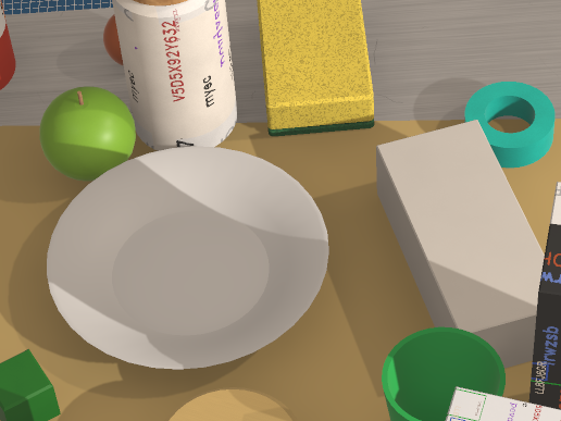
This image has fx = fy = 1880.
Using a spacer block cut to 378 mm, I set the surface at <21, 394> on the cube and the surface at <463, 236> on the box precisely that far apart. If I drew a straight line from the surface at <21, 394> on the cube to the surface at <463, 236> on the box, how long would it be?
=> 378 mm
